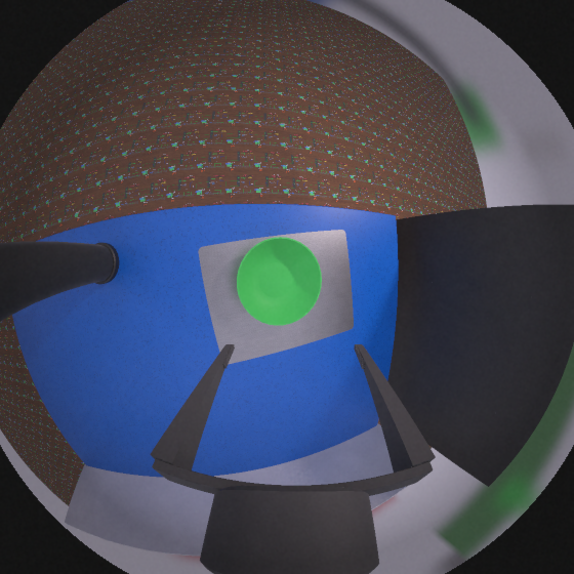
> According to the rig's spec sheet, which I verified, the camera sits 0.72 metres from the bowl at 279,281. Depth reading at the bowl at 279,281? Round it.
0.72 metres.
